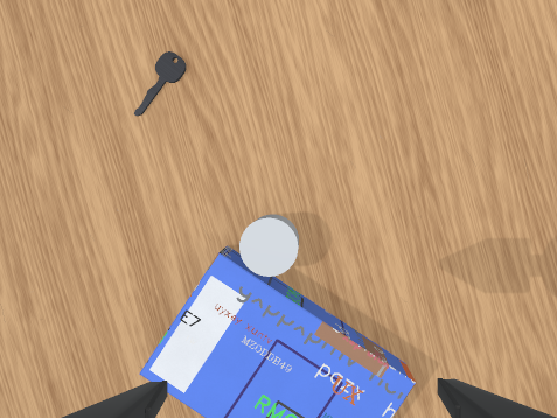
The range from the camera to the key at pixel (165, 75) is 13.3in.
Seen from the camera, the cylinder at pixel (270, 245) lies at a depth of 12.1in.
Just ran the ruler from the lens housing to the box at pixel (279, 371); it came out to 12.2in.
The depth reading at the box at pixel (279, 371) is 12.2in.
